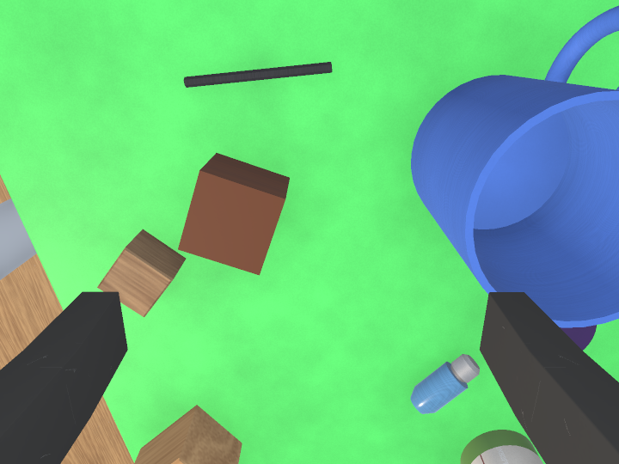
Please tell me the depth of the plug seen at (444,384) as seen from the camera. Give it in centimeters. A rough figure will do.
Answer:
32
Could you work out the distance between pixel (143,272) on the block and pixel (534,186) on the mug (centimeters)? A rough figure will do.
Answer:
23
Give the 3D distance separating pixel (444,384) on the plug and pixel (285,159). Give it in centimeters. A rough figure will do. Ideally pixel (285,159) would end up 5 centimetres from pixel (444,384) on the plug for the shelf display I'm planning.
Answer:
17
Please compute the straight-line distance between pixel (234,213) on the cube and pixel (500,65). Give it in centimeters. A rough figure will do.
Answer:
16
